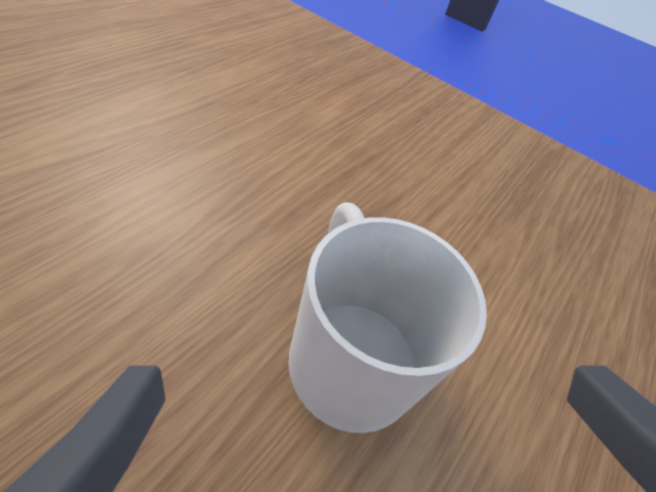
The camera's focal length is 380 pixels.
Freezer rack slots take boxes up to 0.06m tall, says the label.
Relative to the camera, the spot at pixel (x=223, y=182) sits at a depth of 0.32m.
